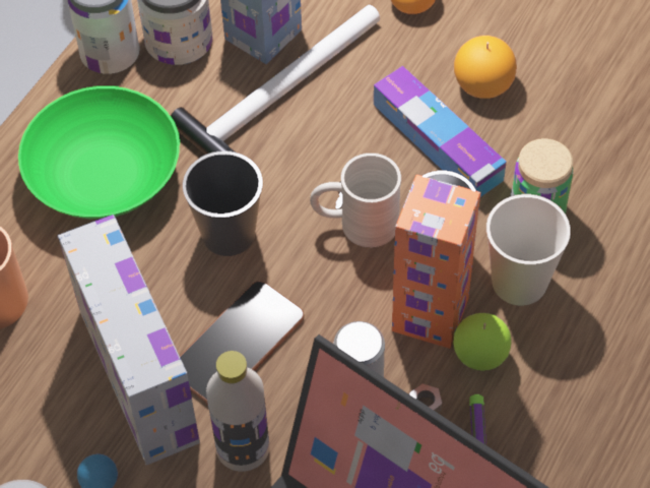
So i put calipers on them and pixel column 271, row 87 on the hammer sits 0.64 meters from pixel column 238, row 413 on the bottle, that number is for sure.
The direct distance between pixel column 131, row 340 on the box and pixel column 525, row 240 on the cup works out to 0.6 meters.
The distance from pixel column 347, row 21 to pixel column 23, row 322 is 0.7 meters.
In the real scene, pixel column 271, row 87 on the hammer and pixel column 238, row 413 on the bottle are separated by 0.64 meters, point to point.
